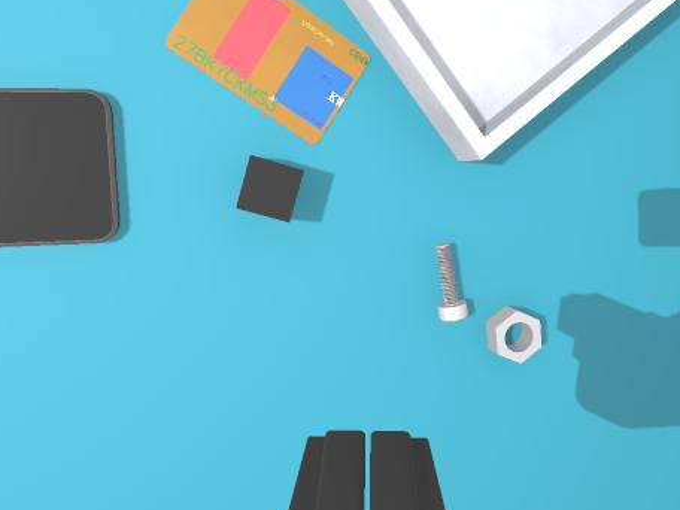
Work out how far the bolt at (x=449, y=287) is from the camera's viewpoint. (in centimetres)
31.5cm.

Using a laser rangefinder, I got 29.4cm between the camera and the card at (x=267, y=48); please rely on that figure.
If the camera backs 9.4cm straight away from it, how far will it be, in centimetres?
38.8cm.

